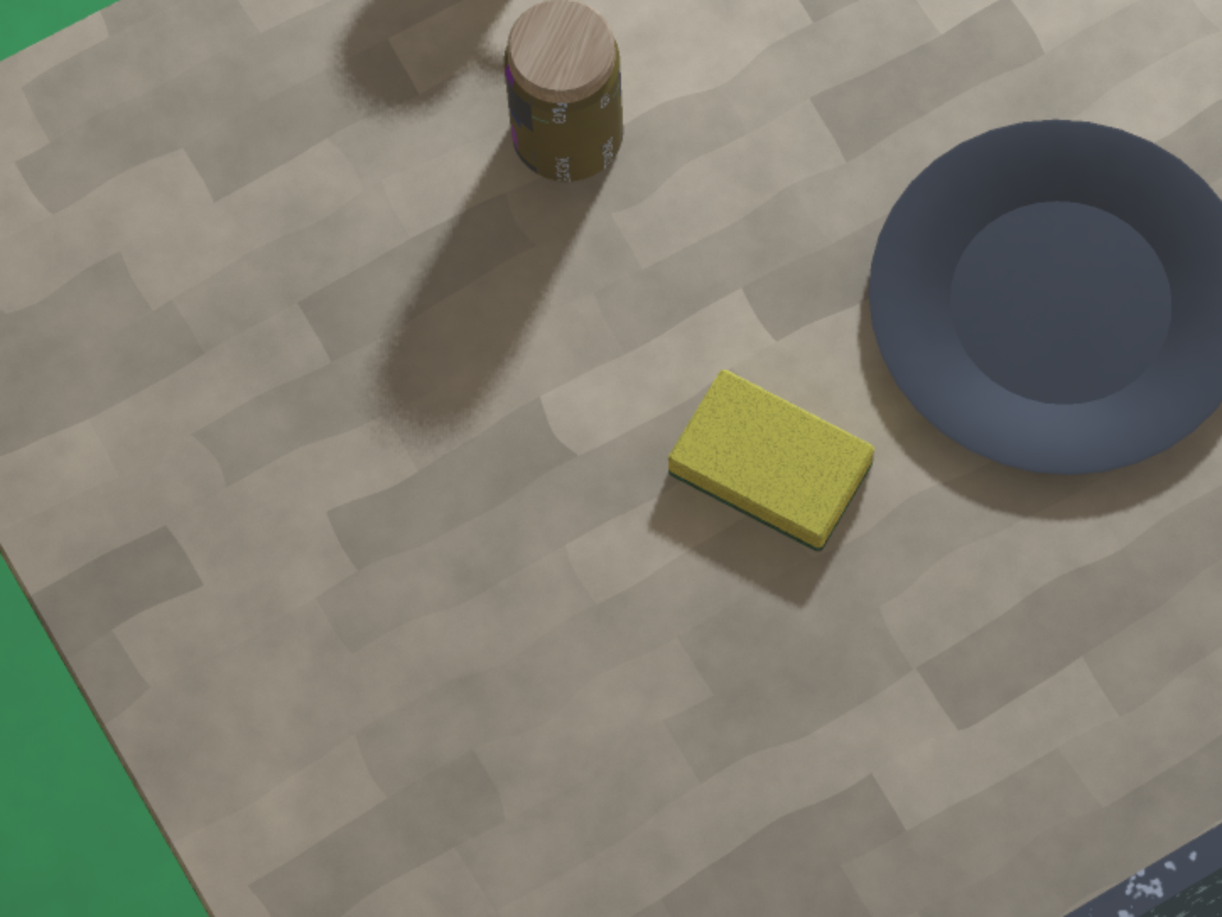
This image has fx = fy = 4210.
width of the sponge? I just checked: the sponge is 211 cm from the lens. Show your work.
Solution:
Distance = 211.0 cm (your figure)
Edge pixels: (743, 511), (798, 407)
Apparent size = sqrt((798 - 743)**2 + (511 - 407)**2) = 118 px
Actual size = distance * apparent size / focal length = 211.0 * 118 / 4210 = 5.9 cm
